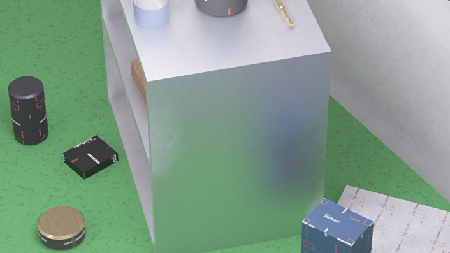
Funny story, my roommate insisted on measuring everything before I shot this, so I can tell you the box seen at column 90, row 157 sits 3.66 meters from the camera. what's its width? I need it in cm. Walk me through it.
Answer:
Distance = 366.0 cm, as given
Endpoints: (71, 167), (109, 146)
Size in pixels = sqrt((109 - 71)^2 + (167 - 146)^2) = 43 px
Focal length ≈ 1560 px
Real size = distance * size in pixels / focal length = 366.0 * 43 / 1560 = 10.1 cm
